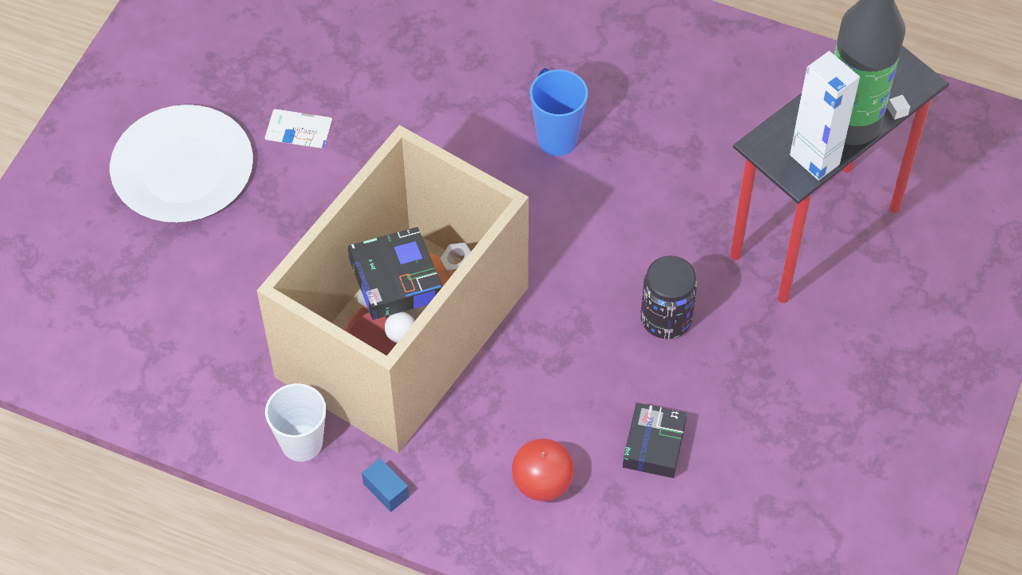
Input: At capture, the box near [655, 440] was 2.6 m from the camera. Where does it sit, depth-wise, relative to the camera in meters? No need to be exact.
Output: 2.6 m.
